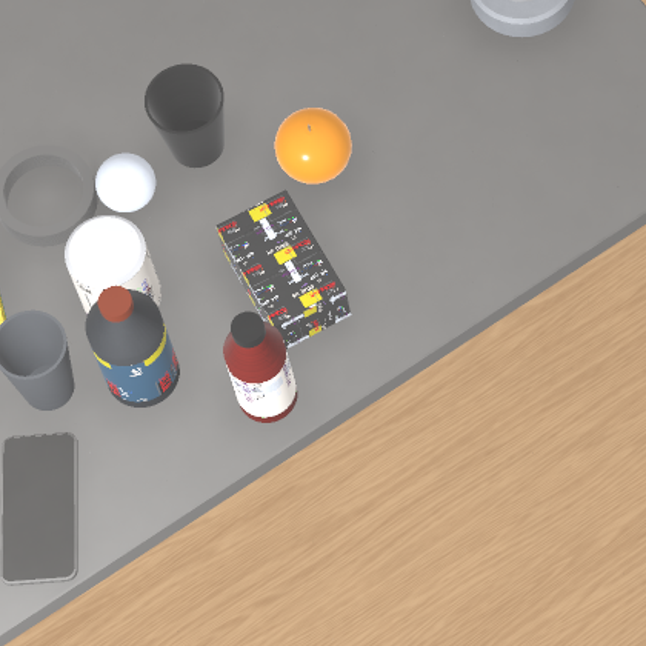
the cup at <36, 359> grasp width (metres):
0.07
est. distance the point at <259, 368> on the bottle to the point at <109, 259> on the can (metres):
0.18
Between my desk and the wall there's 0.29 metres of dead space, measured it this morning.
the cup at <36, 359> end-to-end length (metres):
0.09
